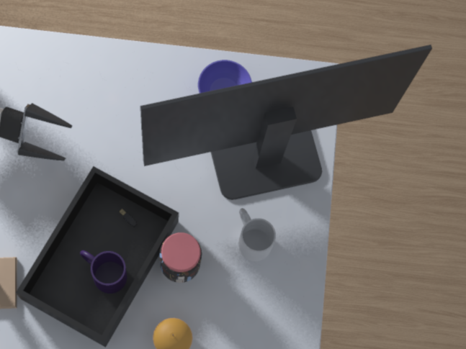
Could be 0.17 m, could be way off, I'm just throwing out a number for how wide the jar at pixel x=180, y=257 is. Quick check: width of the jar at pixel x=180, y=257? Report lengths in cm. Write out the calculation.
Distance ≈ 200.2 cm
Endpoints: (160, 257), (201, 257)
Size in the image = 201 - 160 = 41 px
Focal length ≈ 1030 px
Real size = distance × size in the image / focal length = 200.2 × 41 / 1030 = 8.0 cm
